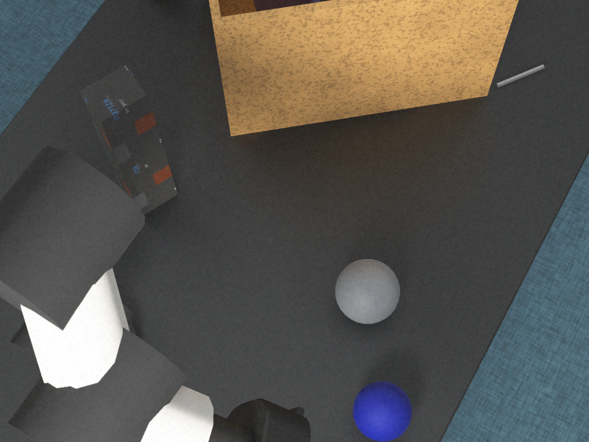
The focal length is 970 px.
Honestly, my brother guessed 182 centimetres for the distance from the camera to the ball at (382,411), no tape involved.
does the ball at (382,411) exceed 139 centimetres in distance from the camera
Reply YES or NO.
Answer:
NO
